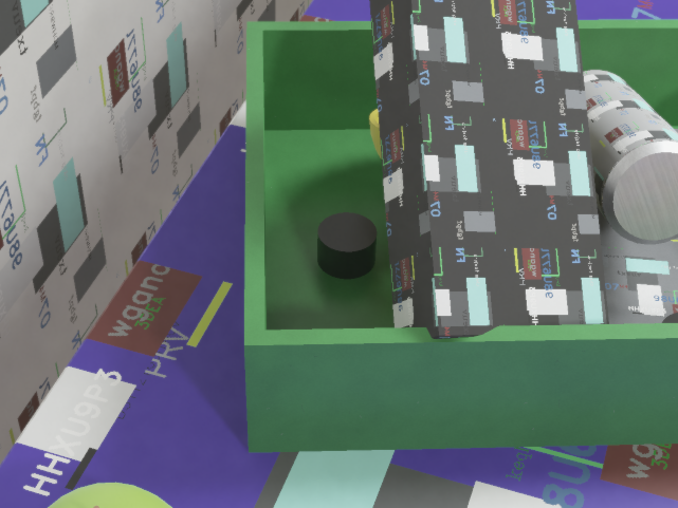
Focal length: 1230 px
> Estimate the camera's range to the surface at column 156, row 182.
133.7 cm
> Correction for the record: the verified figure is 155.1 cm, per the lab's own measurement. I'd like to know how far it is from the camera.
155.1 cm
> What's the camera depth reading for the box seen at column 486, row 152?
65.2 cm
